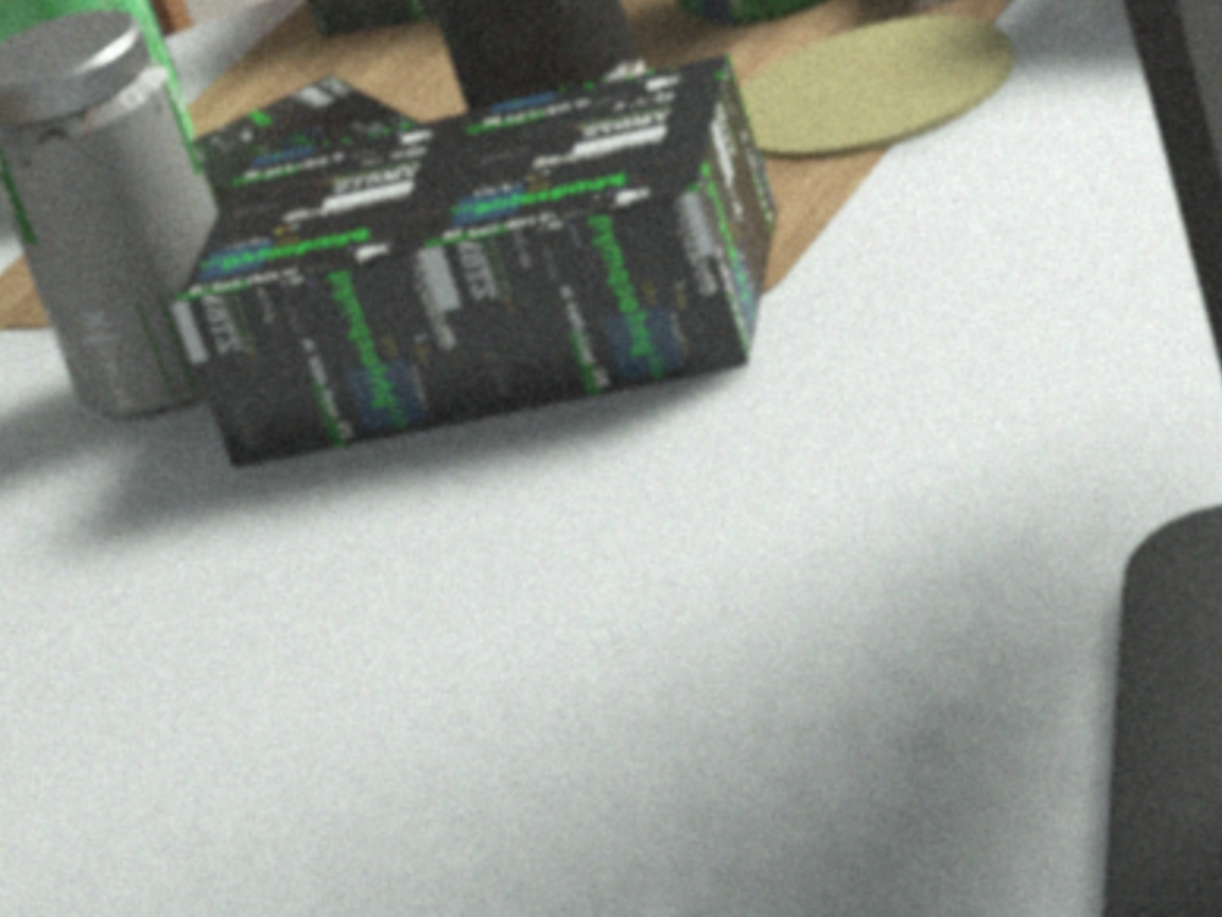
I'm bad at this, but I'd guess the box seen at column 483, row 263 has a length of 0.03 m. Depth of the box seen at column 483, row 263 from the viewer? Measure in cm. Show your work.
Real size ~ 19.8 cm
Edge pixels: (183, 333), (773, 201)
Size in pixels = sqrt((773 - 183)**2 + (333 - 201)**2) = 605 px
Focal length ~ 4070 px
Distance = focal length * real size / size in pixels = 4070 * 19.8 / 605 = 133.2 cm
